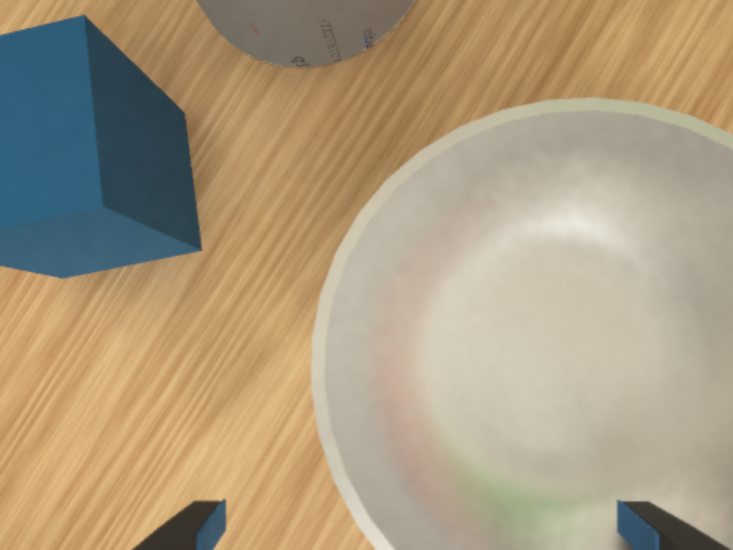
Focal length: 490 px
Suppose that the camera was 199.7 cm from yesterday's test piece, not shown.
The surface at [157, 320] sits 14.9 cm from the camera.
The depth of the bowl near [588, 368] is 12.6 cm.
